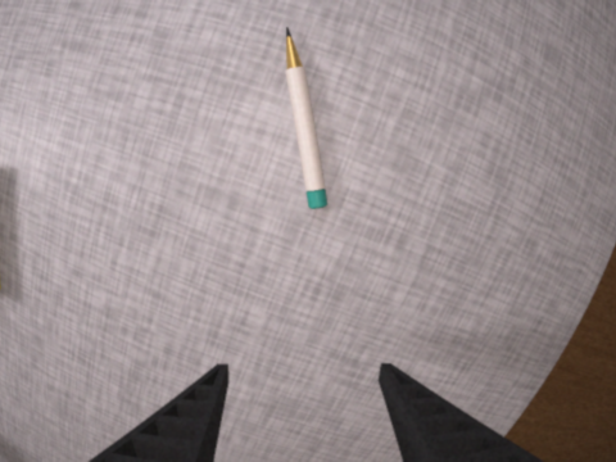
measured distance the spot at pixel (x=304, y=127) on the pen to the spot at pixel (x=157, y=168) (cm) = 9
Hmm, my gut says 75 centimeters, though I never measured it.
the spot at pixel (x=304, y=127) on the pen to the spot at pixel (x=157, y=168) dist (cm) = 9
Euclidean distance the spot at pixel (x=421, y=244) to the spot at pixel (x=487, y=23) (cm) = 15
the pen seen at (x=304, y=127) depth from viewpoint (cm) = 19
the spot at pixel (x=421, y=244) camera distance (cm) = 21
